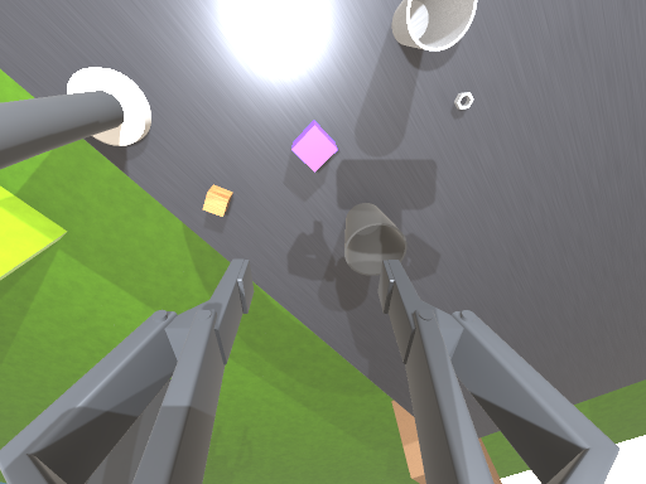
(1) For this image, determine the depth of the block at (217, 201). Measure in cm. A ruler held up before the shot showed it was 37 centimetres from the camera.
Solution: 37 centimetres
